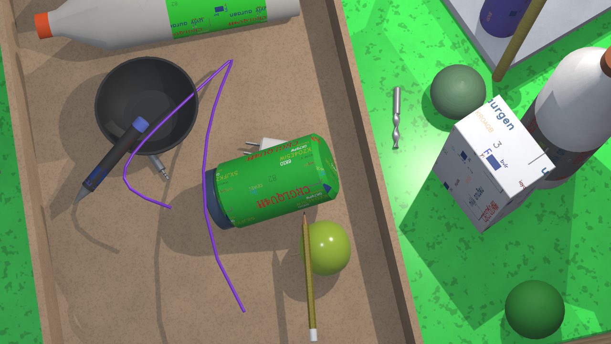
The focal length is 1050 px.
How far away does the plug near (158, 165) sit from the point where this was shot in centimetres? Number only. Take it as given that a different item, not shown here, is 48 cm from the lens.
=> 124.2
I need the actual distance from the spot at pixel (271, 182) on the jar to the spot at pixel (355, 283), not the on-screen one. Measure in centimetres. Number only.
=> 16.6
